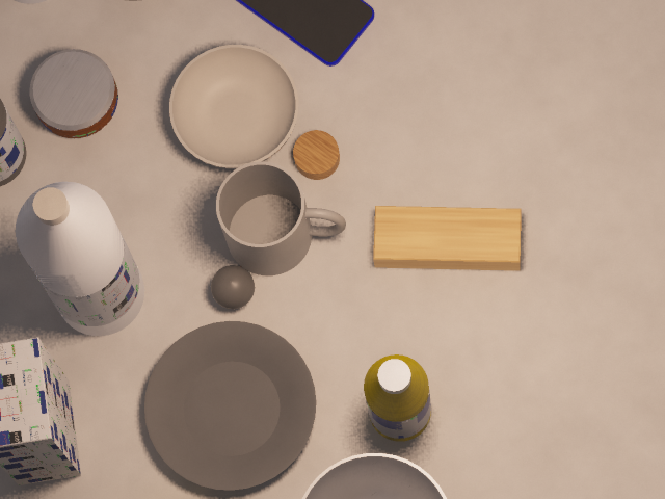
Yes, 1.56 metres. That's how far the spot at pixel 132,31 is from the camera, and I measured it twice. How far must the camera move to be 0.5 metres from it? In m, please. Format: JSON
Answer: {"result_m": 1.06}
